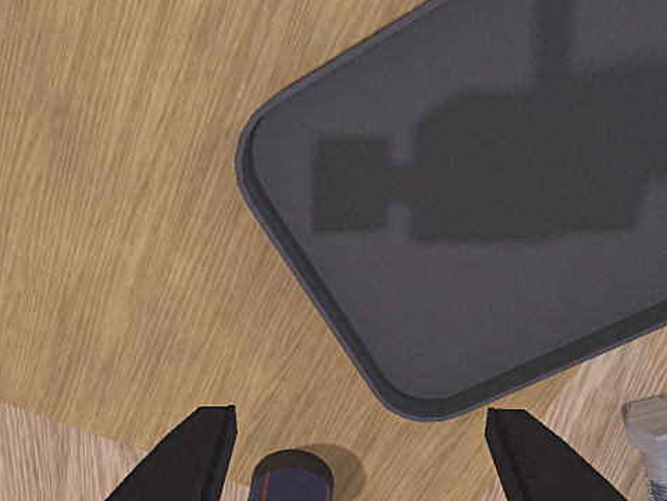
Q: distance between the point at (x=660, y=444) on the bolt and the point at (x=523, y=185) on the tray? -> approx. 0.163 meters
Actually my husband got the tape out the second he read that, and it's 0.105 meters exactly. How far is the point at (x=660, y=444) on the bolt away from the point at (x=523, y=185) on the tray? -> 0.105 meters
